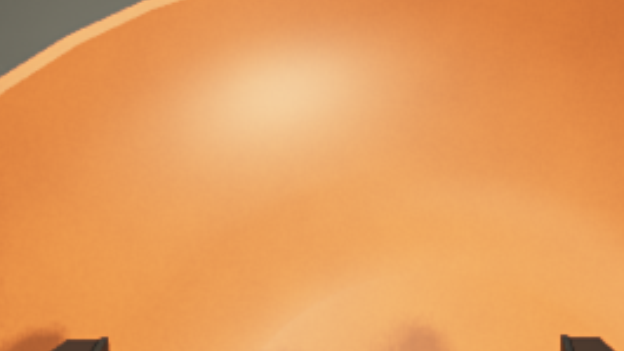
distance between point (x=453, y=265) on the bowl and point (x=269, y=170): 39 mm
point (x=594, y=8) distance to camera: 183 mm
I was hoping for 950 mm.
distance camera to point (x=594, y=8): 183 mm
